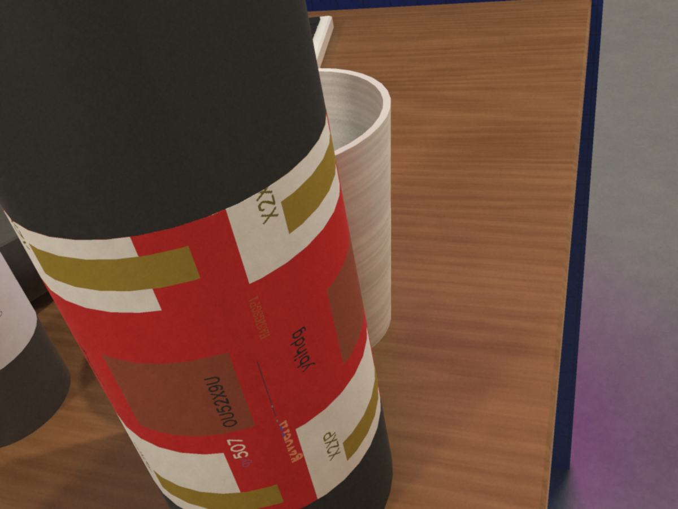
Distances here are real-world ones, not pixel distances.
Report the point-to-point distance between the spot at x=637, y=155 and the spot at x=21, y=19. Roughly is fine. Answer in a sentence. The direct distance between the spot at x=637, y=155 and the spot at x=21, y=19 works out to 176 cm.
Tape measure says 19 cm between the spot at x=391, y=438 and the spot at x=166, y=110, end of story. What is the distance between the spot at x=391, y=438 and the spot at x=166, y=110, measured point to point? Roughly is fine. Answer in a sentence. The vector from the spot at x=391, y=438 to the spot at x=166, y=110 has a length of 19 cm.
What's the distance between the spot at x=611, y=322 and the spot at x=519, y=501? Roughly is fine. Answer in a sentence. As the crow flies, the spot at x=611, y=322 to the spot at x=519, y=501 is 111 cm.
